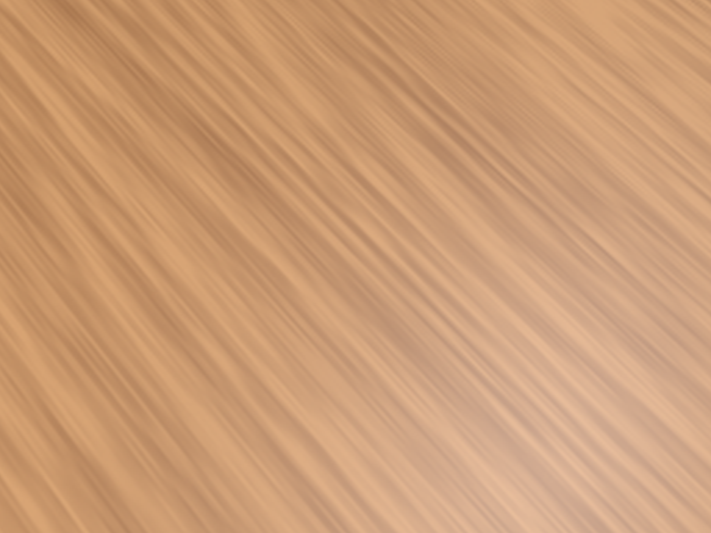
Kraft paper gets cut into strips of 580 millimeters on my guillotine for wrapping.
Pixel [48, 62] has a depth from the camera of 246 millimeters.
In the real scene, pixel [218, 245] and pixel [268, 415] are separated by 31 millimeters, point to point.
